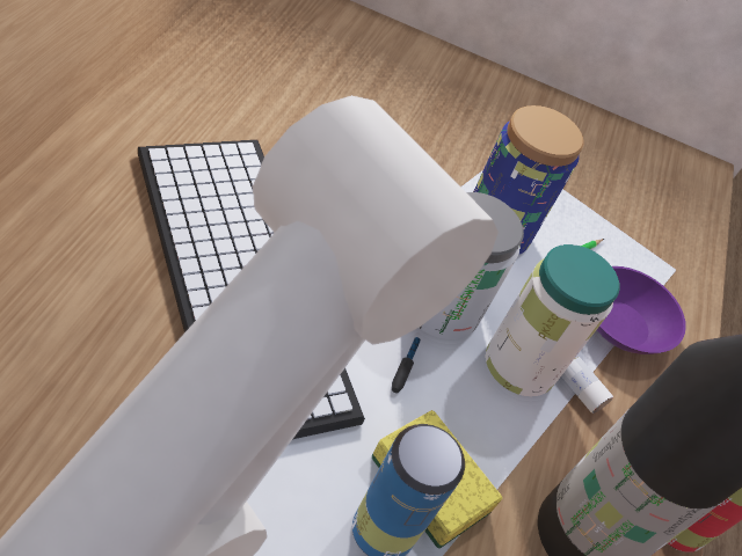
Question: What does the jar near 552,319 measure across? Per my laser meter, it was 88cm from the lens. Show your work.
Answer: Distance = 88.0 cm (given)
Edge pixels: (519, 295), (583, 345)
Apparent span = √((583 - 519)² + (345 - 295)²) = 81 px
Focal length ≈ 810 px
Actual span = distance × apparent span / focal length = 88.0 × 81 / 810 = 8.8 cm
